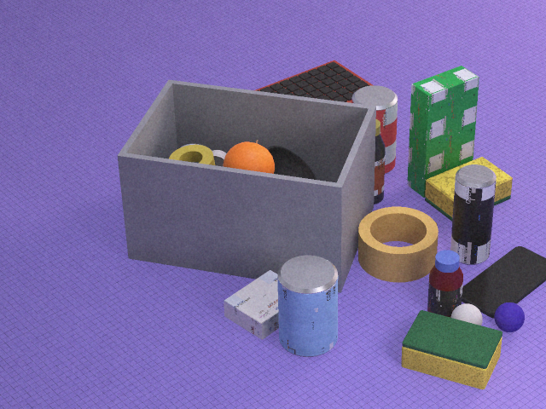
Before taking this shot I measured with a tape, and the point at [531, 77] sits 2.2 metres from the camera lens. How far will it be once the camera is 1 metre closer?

1.2 metres.

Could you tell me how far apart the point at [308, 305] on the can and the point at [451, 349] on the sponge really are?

About 0.18 metres.

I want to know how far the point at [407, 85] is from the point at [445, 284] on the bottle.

About 0.59 metres.

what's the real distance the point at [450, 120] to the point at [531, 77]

About 0.37 metres.

